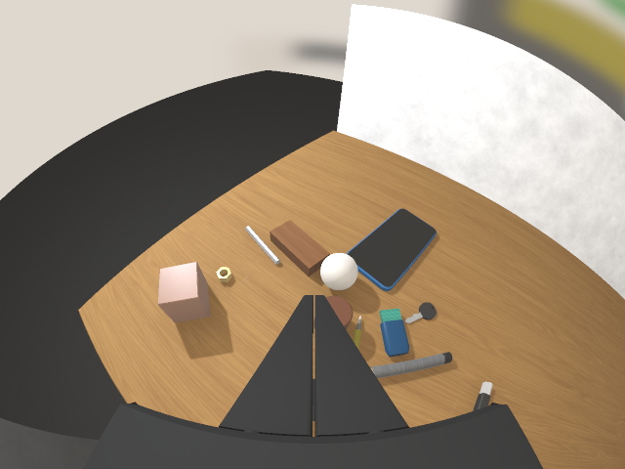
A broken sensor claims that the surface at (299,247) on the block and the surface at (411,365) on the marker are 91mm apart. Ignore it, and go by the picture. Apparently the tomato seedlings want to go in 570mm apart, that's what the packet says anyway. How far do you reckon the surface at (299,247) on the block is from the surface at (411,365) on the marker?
188mm.

